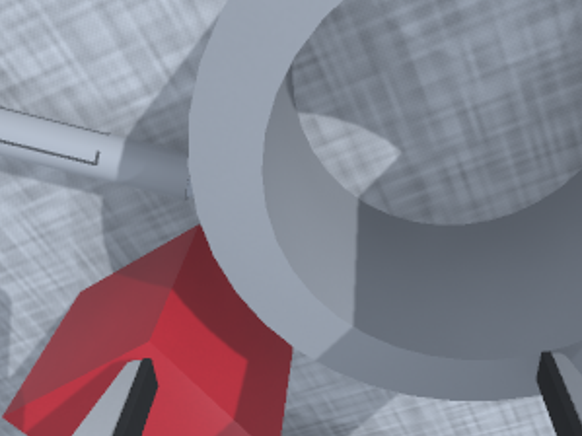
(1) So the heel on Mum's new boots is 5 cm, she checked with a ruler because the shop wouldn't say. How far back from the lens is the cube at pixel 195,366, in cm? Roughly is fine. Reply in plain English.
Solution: The depth of the cube at pixel 195,366 is 13 cm.
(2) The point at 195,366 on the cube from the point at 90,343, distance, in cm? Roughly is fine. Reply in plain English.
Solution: Between the point at 195,366 on the cube and the point at 90,343, the distance is 3 cm.
